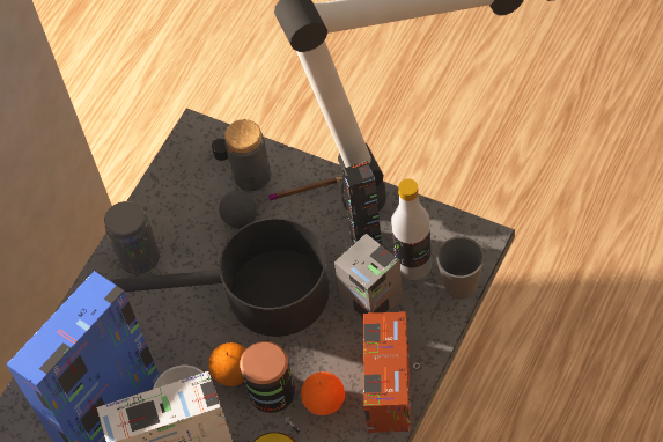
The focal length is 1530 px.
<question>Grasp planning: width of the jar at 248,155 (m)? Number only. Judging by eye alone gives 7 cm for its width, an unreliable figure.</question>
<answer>0.06</answer>
